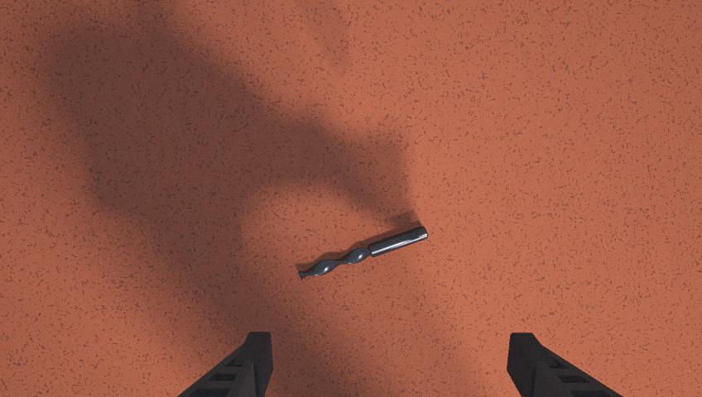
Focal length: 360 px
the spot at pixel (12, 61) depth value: 0.178 m.
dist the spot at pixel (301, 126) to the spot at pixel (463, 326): 0.144 m.
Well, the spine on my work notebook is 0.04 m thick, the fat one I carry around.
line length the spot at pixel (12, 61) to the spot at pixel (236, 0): 0.113 m.
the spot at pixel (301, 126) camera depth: 0.19 m.
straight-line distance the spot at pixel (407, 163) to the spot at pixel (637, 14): 0.147 m.
